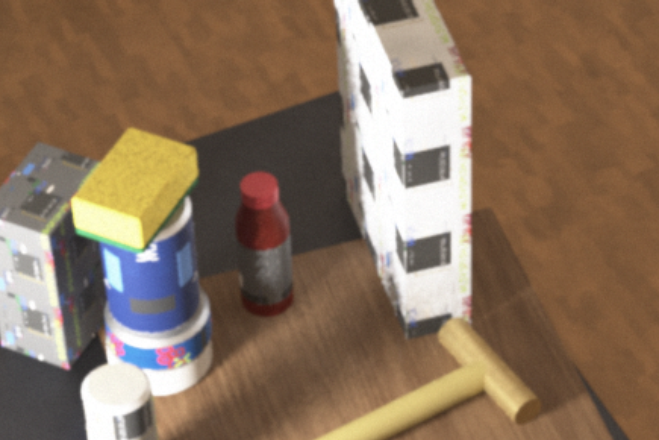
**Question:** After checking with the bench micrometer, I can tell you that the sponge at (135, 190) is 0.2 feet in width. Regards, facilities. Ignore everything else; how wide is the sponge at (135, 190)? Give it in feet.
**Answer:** 0.2 feet

